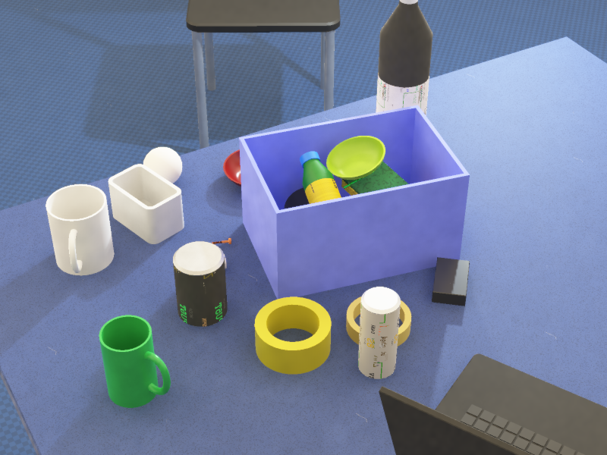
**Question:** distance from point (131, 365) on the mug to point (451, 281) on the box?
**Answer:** 1.7 ft

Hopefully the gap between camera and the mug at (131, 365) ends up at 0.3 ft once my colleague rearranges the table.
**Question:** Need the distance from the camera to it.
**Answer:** 4.7 ft

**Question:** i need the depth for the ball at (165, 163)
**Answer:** 6 ft

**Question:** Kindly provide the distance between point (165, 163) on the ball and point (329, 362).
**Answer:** 1.6 ft

